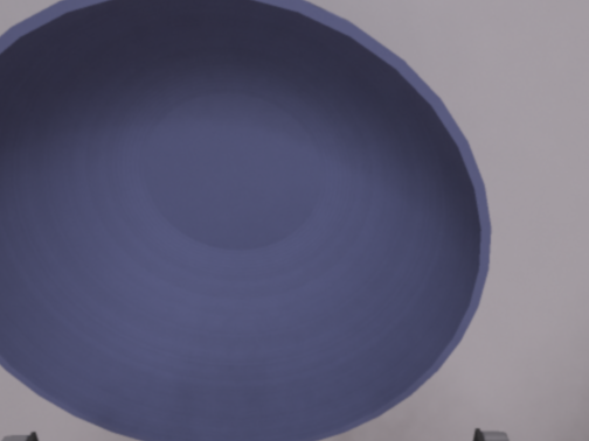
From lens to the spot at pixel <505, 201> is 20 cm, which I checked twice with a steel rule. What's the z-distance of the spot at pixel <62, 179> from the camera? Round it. about 18 cm
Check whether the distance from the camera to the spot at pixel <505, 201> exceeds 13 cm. yes
